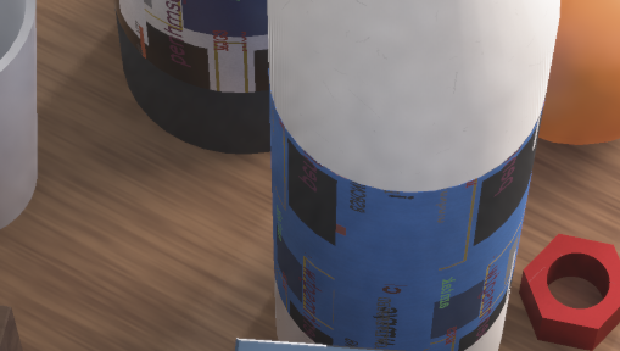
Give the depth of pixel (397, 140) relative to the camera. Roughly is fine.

21 inches

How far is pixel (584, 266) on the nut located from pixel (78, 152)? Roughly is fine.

7 inches

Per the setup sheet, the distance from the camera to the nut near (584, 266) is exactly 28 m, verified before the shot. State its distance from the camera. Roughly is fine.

Roughly 28 inches. The 28 m figure must have the wrong number or unit.

